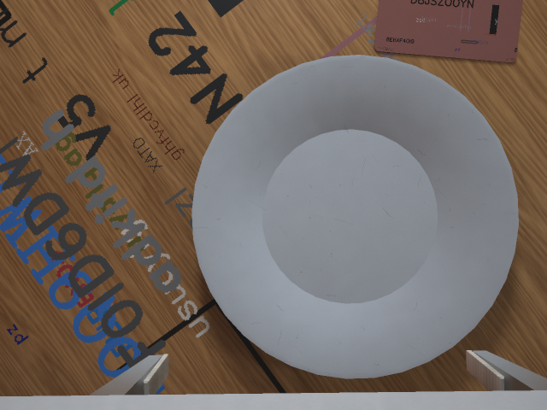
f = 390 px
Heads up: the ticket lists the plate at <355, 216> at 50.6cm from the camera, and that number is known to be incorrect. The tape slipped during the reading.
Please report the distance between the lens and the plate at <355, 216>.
Around 23.9cm.

